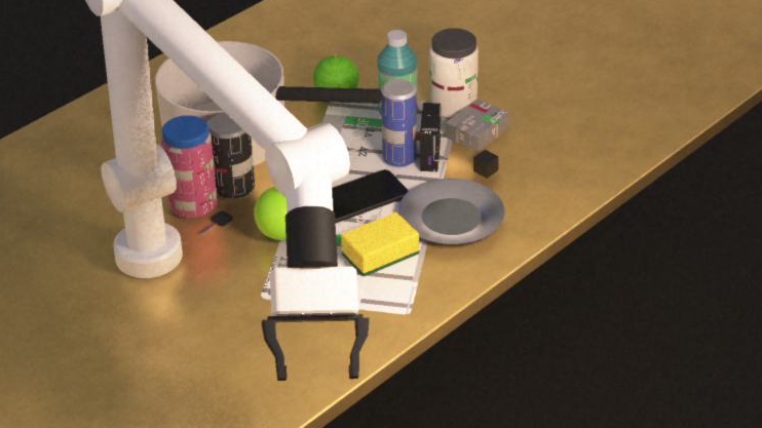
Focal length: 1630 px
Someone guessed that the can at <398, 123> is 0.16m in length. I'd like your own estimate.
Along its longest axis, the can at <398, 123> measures 0.14m.
